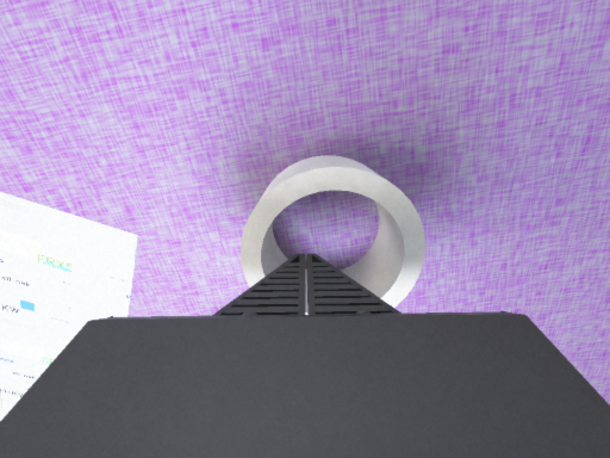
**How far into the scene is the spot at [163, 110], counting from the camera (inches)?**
5.8 in

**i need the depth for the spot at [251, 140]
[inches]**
6.1 in

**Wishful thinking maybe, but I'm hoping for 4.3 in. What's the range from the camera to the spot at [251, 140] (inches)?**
6.1 in

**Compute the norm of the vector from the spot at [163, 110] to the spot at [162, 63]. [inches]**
0.9 in

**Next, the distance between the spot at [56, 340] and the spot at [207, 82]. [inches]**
10.1 in

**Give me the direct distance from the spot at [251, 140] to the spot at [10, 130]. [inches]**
5.8 in

